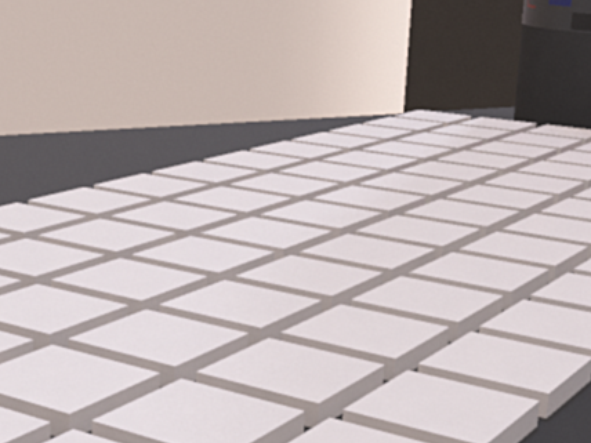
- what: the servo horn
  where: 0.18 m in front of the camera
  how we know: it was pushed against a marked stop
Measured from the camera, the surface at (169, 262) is 0.194 m away.
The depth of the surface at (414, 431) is 0.133 m.
